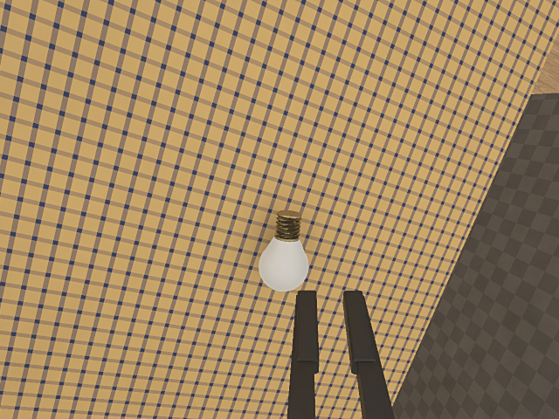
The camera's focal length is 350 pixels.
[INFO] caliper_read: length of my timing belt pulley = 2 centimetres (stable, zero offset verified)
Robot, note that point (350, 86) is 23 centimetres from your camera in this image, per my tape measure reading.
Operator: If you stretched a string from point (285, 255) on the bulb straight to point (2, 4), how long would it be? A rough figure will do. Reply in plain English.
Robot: It comes to 20 centimetres.
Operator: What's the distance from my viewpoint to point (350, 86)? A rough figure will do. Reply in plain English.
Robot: According to the information above, 23 centimetres.
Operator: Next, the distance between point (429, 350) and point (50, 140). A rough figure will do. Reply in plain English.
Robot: I get 78 centimetres.
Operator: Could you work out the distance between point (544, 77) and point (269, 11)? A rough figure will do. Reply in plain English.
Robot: Straight line: 105 centimetres.
